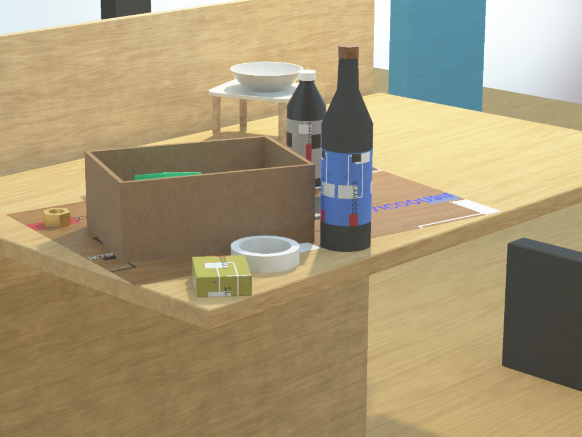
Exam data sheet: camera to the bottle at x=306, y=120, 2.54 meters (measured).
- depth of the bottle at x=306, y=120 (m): 2.54
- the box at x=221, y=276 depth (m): 2.04
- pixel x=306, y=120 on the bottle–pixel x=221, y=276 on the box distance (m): 0.56
